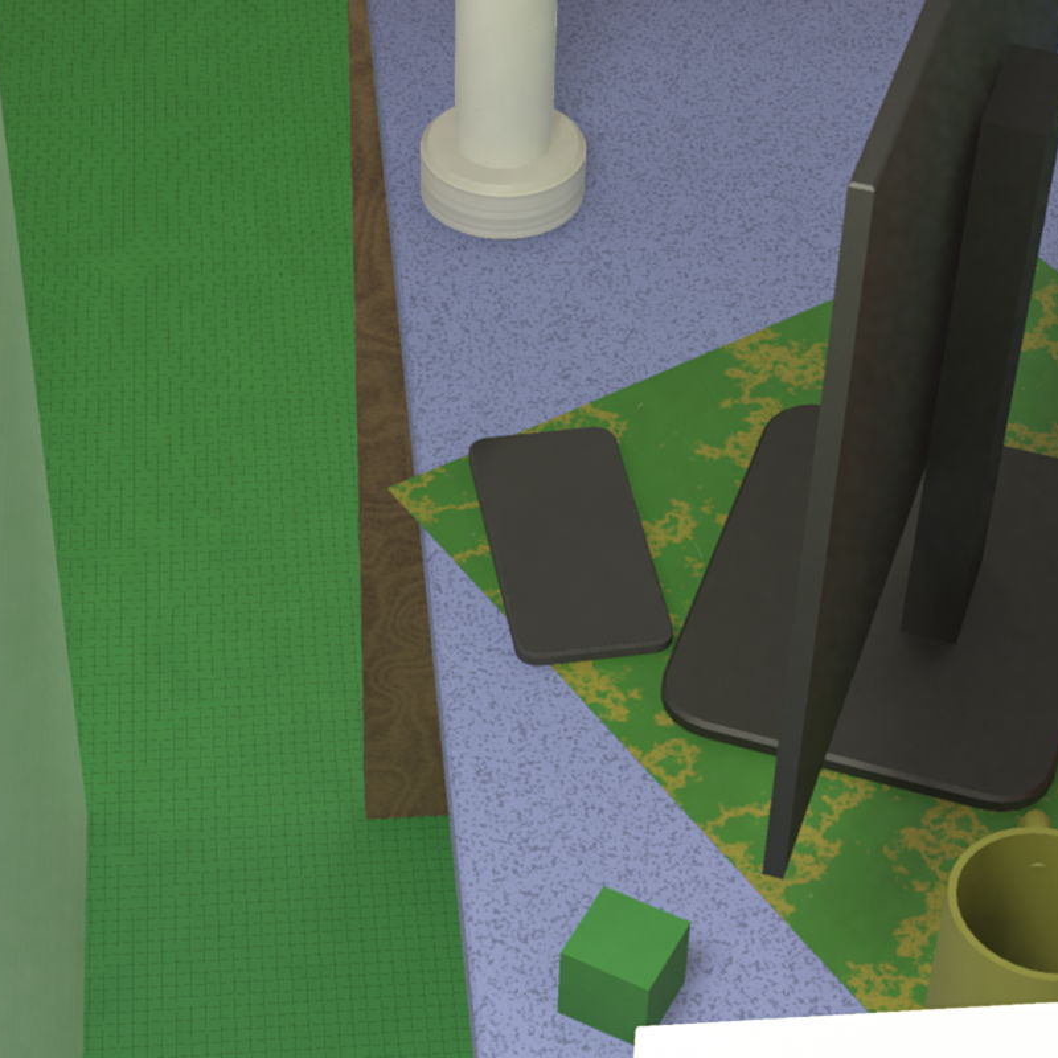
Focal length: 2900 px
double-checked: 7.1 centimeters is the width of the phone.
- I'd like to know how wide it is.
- 7.1 centimeters
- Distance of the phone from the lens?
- 130.3 centimeters
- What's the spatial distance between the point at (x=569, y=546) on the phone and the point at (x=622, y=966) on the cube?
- 26 centimeters
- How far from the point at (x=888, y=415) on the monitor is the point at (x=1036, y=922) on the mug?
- 20.9 centimeters
